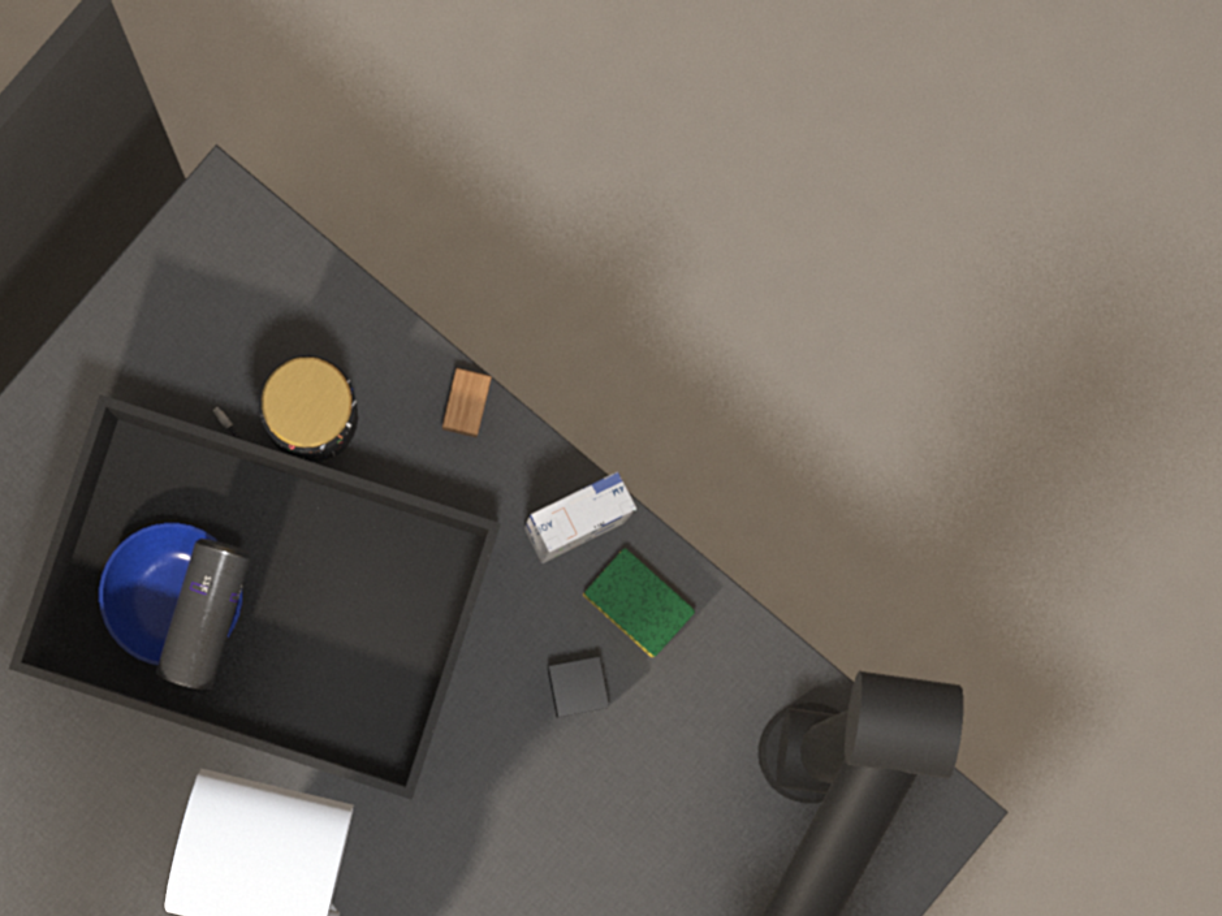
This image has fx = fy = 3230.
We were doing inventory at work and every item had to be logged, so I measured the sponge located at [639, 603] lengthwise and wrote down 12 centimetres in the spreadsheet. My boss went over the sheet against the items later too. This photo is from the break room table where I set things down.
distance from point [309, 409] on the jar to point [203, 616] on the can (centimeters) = 29
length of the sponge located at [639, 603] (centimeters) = 12
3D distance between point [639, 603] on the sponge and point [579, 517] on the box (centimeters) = 25
